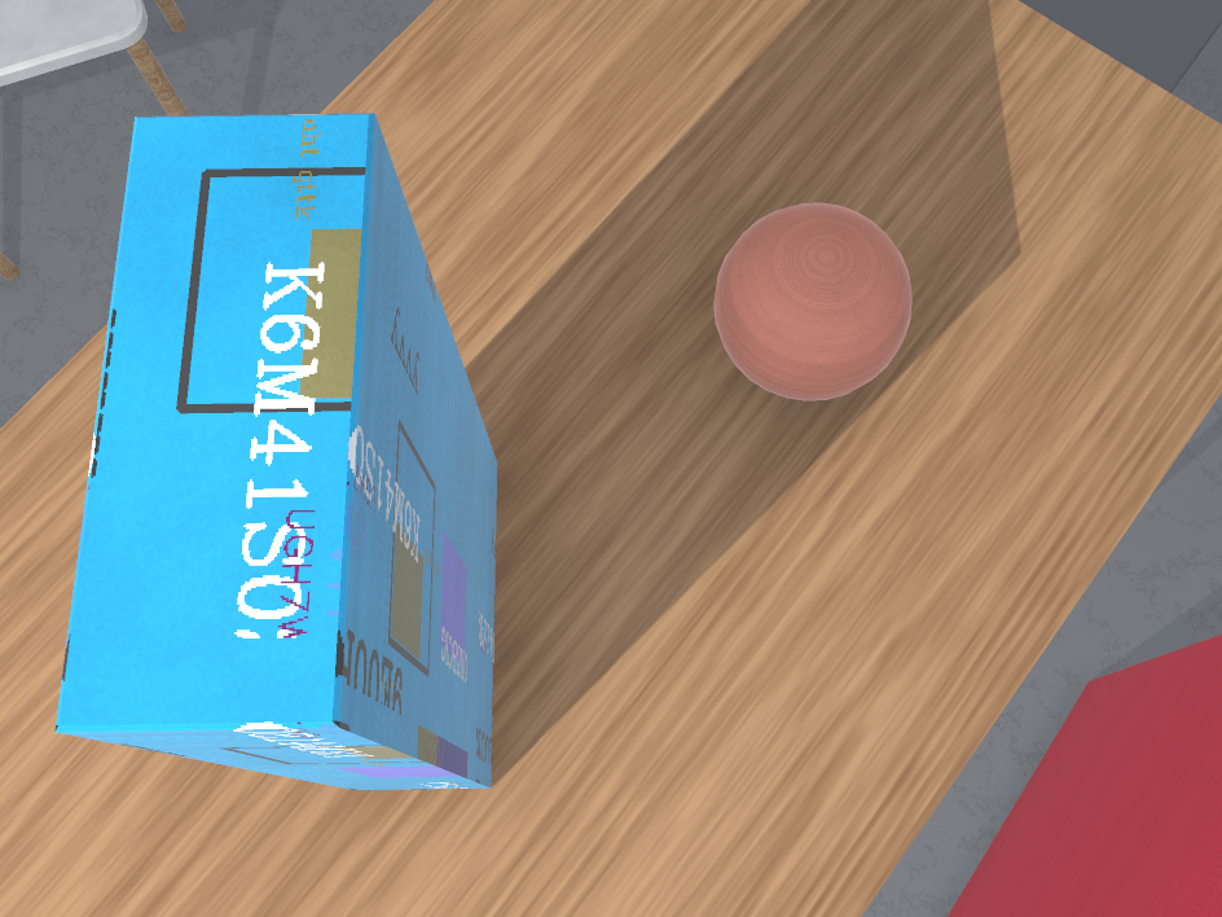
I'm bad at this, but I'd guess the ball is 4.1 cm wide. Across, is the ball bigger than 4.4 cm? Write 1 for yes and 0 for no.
1
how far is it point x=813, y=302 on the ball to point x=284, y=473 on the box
18.3 cm
